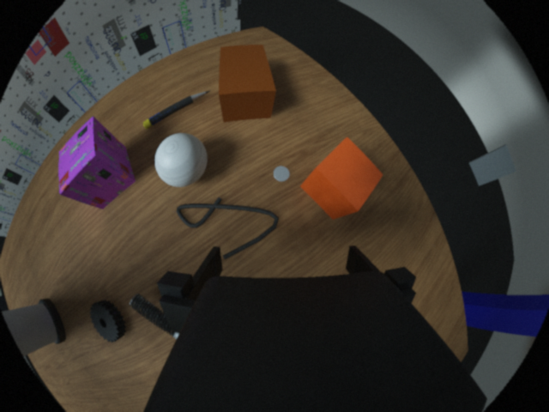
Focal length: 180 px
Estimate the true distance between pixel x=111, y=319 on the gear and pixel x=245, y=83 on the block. 0.327 metres
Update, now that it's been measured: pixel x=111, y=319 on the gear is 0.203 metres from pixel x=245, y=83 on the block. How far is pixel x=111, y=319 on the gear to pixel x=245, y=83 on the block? 0.203 metres
